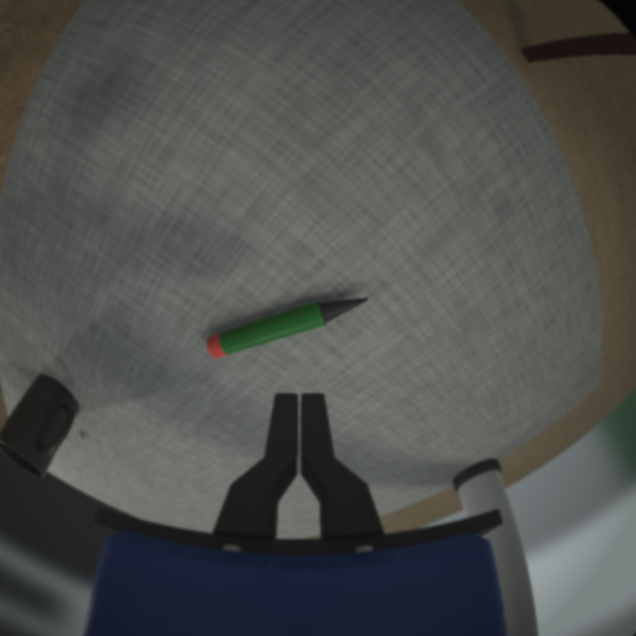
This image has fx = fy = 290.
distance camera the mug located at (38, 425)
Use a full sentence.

The camera is separated from the mug located at (38, 425) by 18.2 centimetres.

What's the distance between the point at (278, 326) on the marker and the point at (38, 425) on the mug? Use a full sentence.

The Euclidean distance from the point at (278, 326) on the marker to the point at (38, 425) on the mug measures 28.9 centimetres.

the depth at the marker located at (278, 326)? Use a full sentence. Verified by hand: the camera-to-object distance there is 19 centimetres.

The marker located at (278, 326) has a depth from the camera of 19 centimetres.

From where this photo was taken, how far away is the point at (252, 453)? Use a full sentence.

The range from the camera to the point at (252, 453) is 30.7 centimetres.

